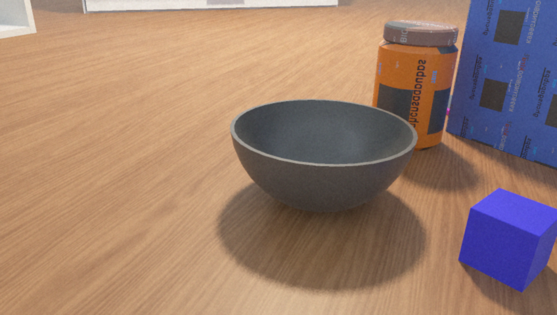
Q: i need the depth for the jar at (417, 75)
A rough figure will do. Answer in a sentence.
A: The jar at (417, 75) is at a depth of 0.39 m.
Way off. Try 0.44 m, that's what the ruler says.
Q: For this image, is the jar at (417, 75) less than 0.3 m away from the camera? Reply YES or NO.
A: NO.
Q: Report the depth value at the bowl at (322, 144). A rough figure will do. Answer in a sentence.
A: The camera sees the bowl at (322, 144) at a depth of 0.44 m.
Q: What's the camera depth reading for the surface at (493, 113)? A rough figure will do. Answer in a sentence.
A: The scene depth at the surface at (493, 113) is 0.48 m.
